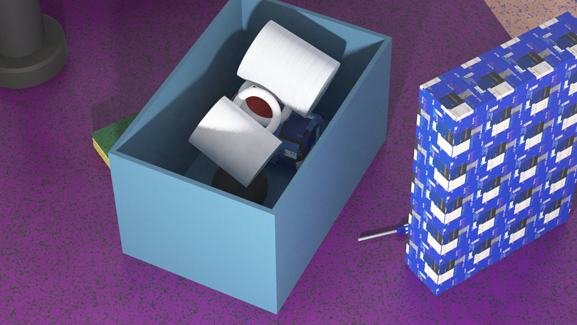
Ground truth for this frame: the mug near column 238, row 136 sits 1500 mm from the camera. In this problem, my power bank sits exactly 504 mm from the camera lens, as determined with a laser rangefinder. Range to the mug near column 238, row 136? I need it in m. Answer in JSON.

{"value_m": 1.5}

